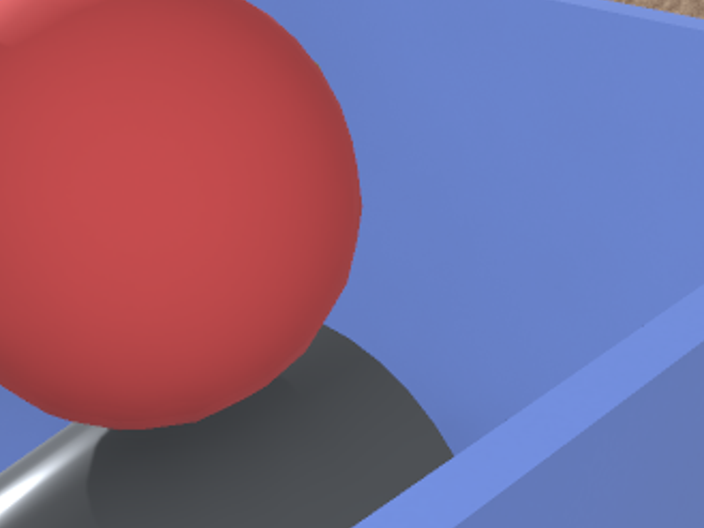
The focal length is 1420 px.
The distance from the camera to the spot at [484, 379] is 282 mm.
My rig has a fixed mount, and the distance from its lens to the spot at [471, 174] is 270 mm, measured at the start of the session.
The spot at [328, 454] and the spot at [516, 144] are 78 mm apart.
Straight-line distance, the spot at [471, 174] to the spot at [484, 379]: 44 mm.
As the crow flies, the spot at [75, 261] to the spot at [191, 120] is 22 mm.
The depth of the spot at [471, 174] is 270 mm.
